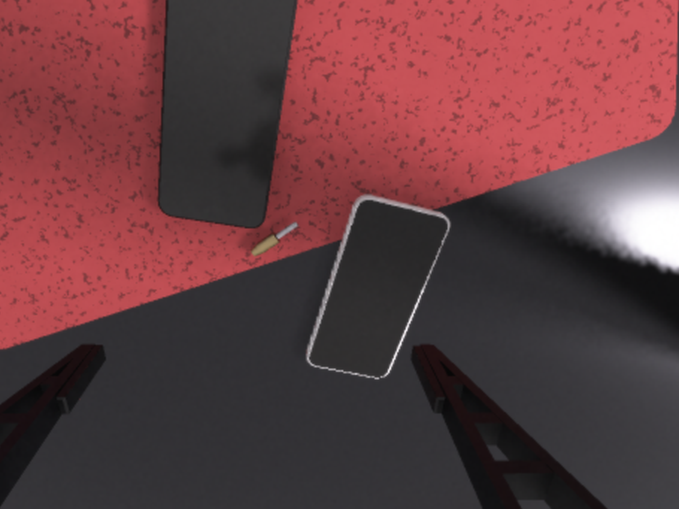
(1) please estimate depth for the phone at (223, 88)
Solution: 233 millimetres
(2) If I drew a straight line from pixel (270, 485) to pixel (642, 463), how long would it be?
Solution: 365 millimetres
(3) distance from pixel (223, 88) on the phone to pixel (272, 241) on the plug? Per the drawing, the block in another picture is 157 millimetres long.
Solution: 104 millimetres
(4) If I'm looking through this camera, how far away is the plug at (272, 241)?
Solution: 275 millimetres
